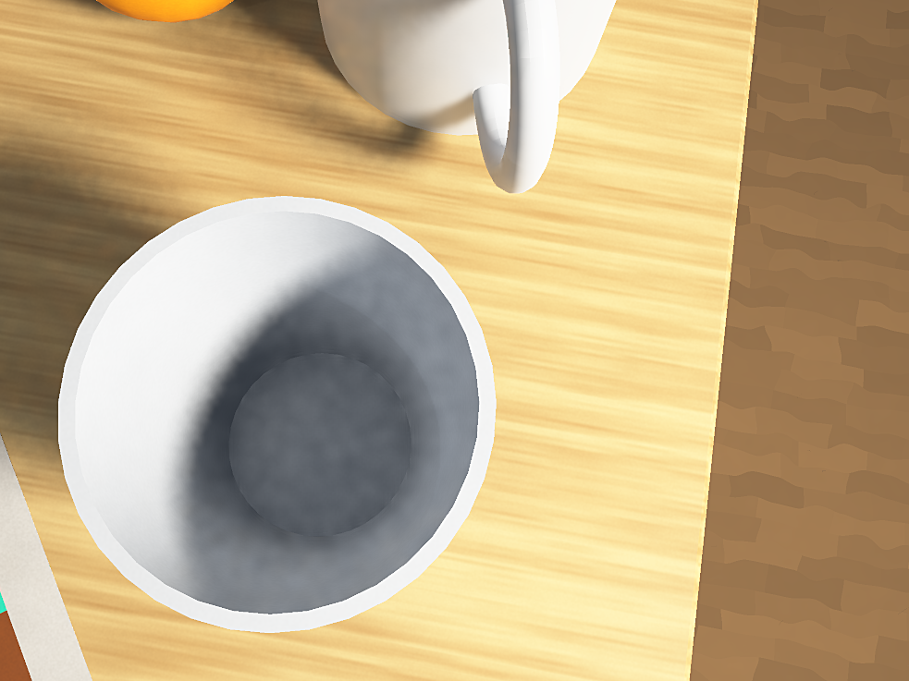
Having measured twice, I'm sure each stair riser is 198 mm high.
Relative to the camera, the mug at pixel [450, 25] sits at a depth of 207 mm.
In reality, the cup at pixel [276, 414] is 77 mm wide.
